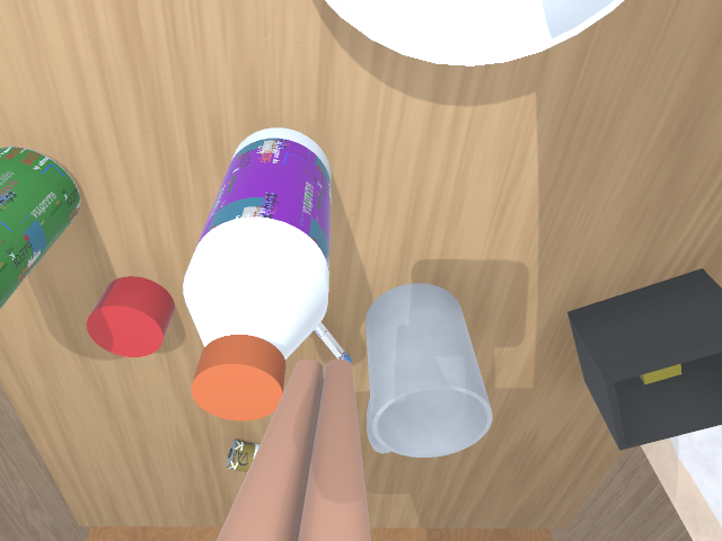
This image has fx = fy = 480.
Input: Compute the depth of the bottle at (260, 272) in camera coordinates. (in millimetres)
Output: approx. 177 mm
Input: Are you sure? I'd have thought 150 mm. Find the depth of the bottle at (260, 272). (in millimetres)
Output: approx. 177 mm
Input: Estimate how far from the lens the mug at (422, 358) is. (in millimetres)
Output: approx. 287 mm
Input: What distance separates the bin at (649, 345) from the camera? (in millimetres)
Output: approx. 318 mm
